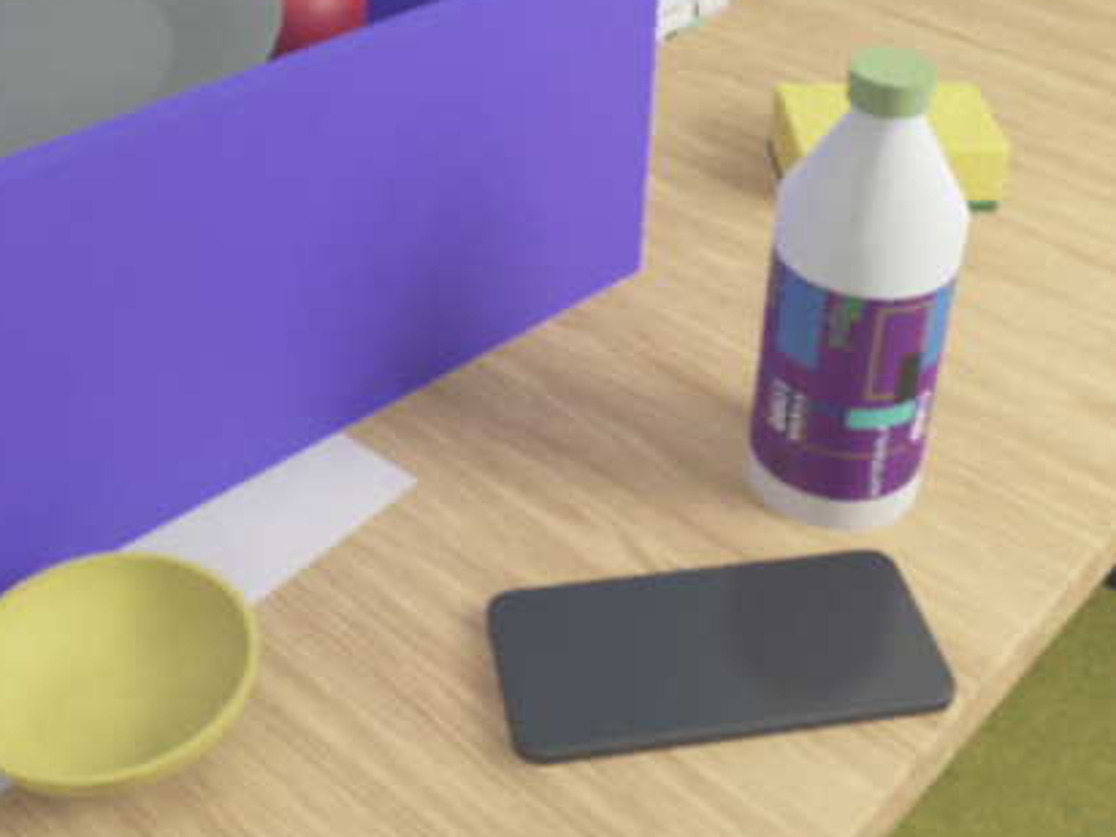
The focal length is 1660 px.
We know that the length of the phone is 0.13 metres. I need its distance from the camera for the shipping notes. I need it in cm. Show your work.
Actual size: about 13.0 cm (given)
Edges: (499, 681), (928, 624)
Apparent size = sqrt((928 - 499)^2 + (681 - 624)^2) = 433 px
Depth = focal length * actual size / apparent size = 1660 * 13.0 / 433 = 49.8 cm
